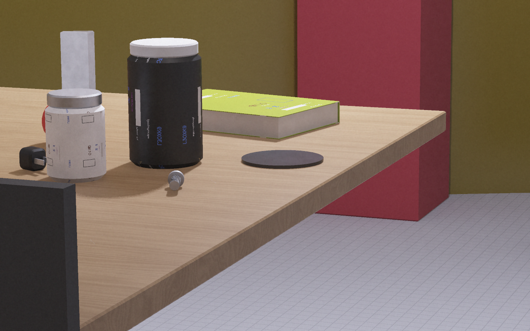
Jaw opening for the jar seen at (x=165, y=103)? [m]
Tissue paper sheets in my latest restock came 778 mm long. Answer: 0.09 m
